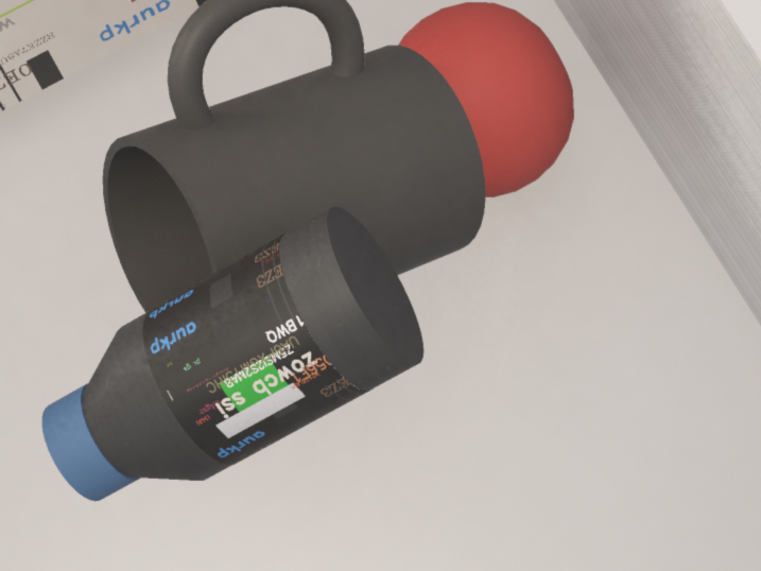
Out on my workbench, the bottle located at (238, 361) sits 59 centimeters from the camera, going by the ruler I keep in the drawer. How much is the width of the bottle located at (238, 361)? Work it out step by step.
Depth ≈ 59.0 cm, as given
Endpoints: (182, 291), (268, 445)
Apparent size = √((268 - 182)² + (445 - 291)²) = 176 px
Focal length ≈ 2200 px
Actual size = depth · apparent size / focal length = 59.0 · 176 / 2200 = 4.7 cm
